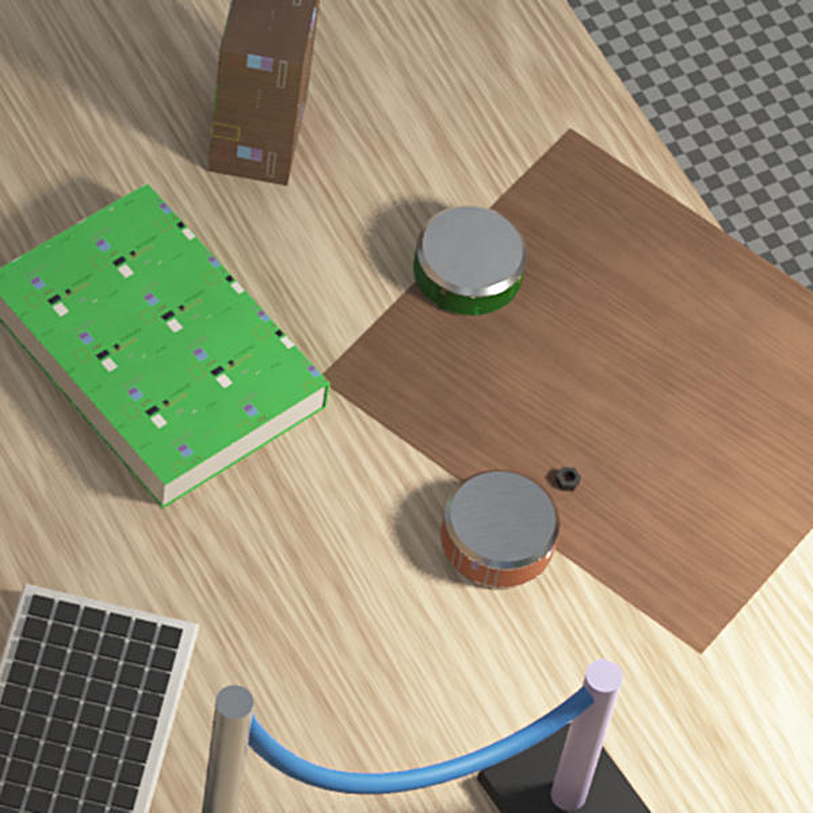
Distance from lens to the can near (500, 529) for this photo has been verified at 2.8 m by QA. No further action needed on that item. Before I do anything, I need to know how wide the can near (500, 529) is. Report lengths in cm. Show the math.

Depth = 280.0 cm, as given
Edges: (444, 515), (556, 542)
Span in the image = √((556 - 444)² + (542 - 515)²) = 115 px
Focal length ≈ 3810 px
Actual span = depth × span in the image / focal length = 280.0 × 115 / 3810 = 8.5 cm
